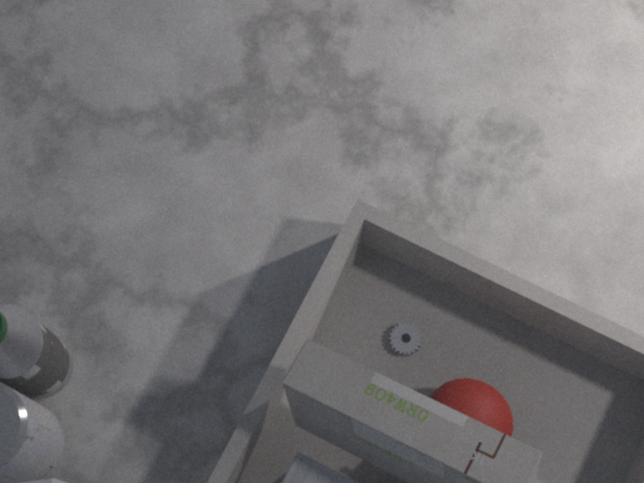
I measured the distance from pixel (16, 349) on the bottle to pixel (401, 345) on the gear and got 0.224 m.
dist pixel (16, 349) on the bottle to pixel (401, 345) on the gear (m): 0.224
